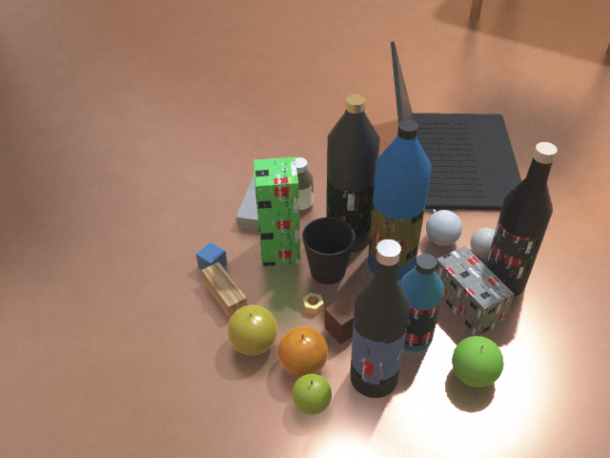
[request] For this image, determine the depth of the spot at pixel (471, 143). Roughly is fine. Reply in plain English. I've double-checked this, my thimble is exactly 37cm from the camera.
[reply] The camera is separated from the spot at pixel (471, 143) by 142cm.
